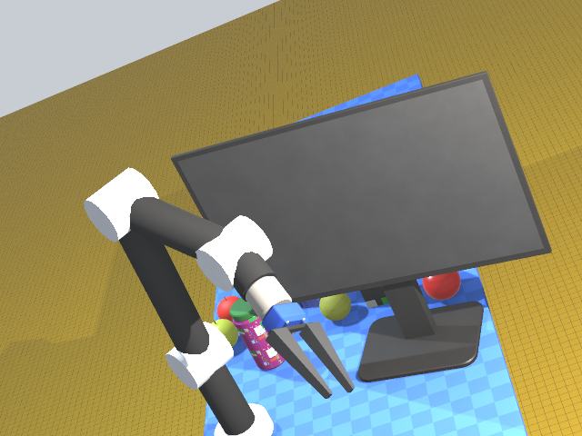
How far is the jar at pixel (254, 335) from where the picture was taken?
7 feet.
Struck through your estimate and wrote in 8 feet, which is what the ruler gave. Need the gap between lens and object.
8 feet.
